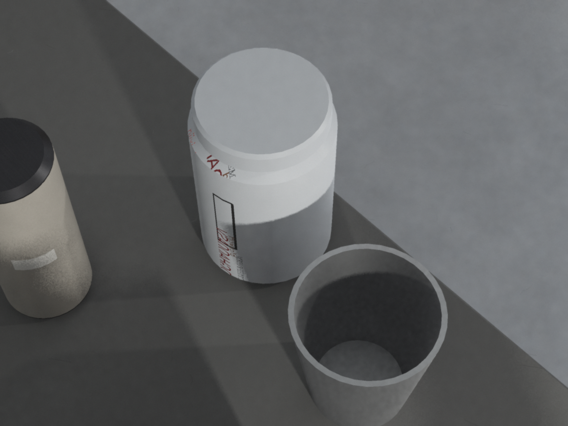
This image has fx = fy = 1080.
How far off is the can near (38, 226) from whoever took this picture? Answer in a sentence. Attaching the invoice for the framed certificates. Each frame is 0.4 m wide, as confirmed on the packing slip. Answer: Its depth is about 0.562 m.
